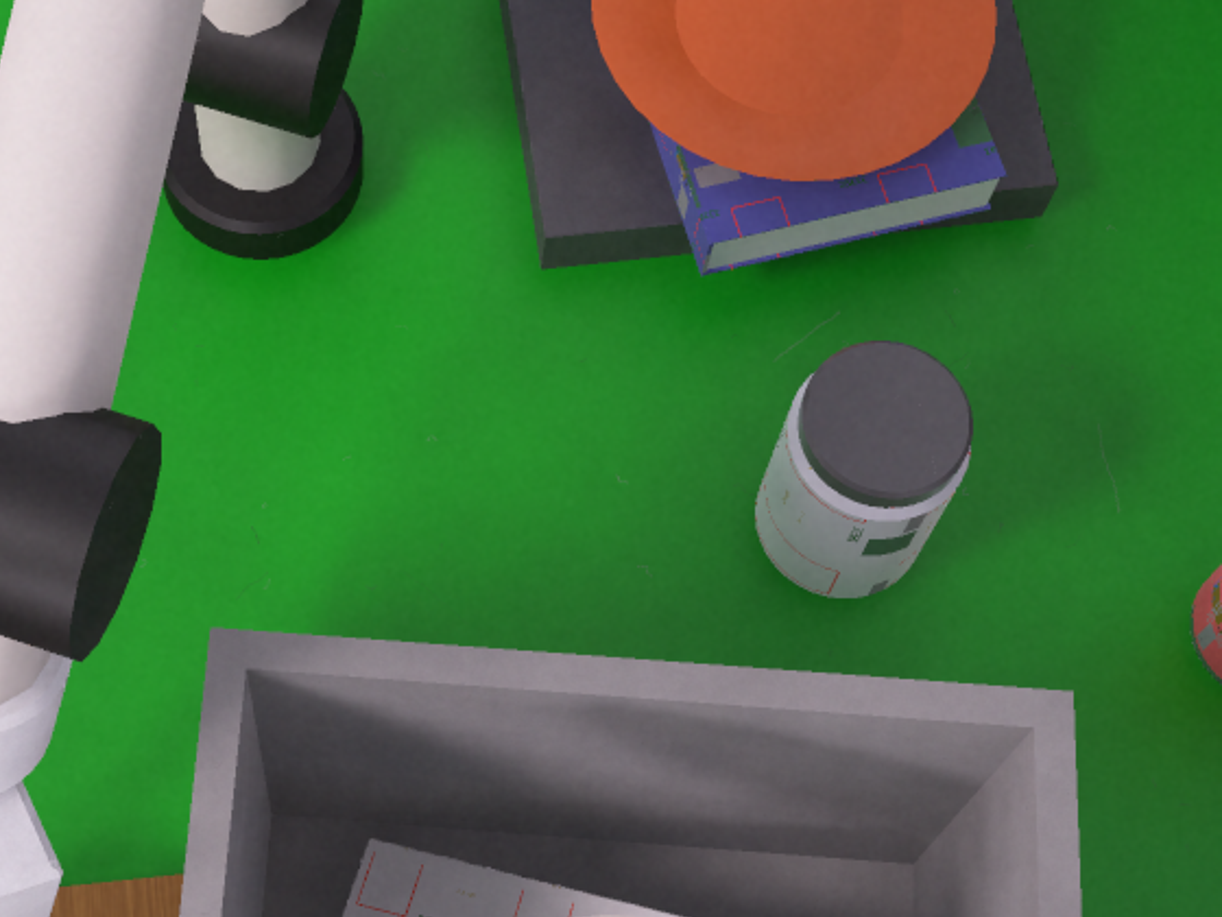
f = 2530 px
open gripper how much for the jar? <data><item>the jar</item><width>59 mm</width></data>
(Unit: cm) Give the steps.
True size ≈ 5.9 cm (as stated)
There's nothing to calculate: the width is 5.9 cm.
